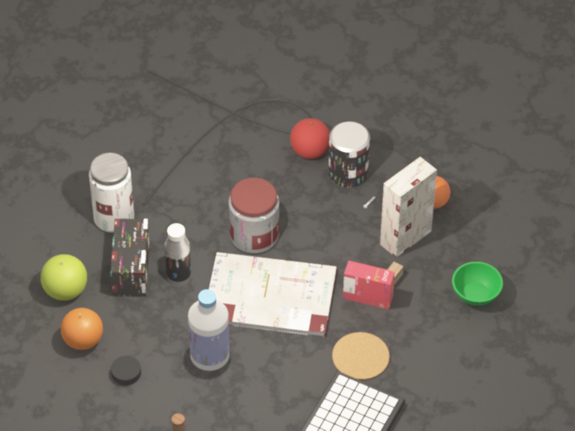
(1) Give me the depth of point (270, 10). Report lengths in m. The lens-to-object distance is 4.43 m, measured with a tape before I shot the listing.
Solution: 4.43 m.
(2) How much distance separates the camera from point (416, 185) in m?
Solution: Around 3.88 m.
